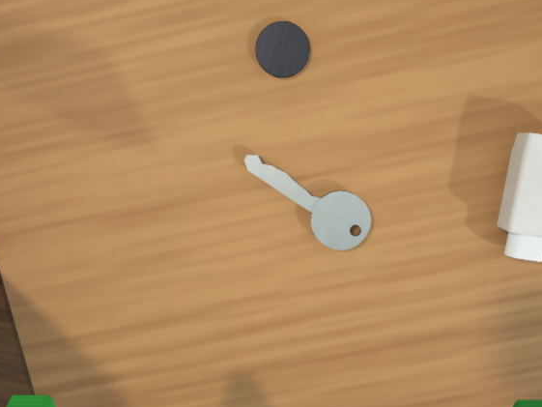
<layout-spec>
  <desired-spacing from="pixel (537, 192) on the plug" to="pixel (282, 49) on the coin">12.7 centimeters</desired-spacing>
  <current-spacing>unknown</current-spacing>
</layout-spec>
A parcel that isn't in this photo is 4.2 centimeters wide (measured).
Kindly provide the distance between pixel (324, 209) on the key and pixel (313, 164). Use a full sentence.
Measured point to point, pixel (324, 209) on the key and pixel (313, 164) are 1.6 centimeters apart.
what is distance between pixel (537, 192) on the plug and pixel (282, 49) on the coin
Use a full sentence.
Measured point to point, pixel (537, 192) on the plug and pixel (282, 49) on the coin are 9.5 centimeters apart.
